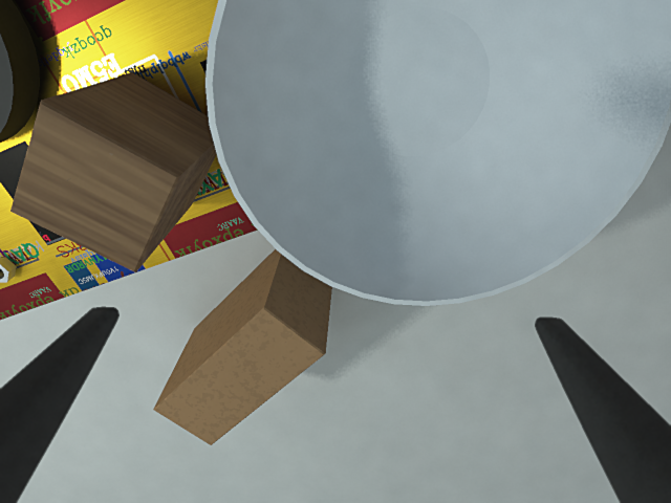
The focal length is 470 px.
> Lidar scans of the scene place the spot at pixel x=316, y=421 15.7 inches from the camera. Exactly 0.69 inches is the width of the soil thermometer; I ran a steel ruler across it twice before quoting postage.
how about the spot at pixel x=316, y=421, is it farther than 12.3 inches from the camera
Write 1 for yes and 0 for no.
1
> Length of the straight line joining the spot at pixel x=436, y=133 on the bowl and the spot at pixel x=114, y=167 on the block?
Approximately 6.9 inches
